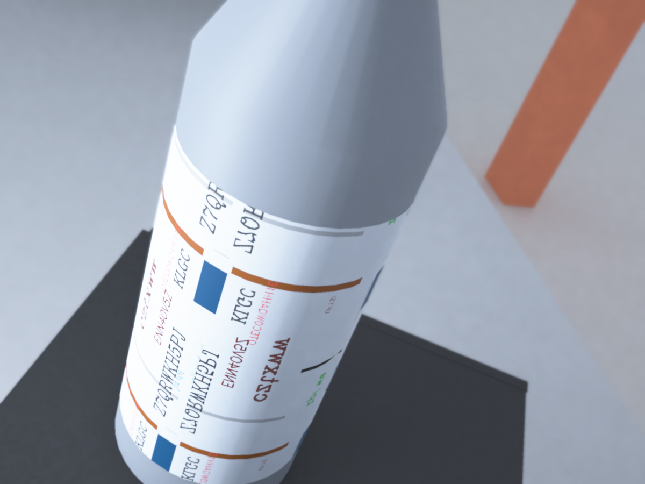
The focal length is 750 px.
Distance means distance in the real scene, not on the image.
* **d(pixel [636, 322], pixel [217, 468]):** 209.9 cm
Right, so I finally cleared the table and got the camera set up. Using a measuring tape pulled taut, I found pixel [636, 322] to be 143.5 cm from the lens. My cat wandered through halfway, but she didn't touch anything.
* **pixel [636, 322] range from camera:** 143.5 cm
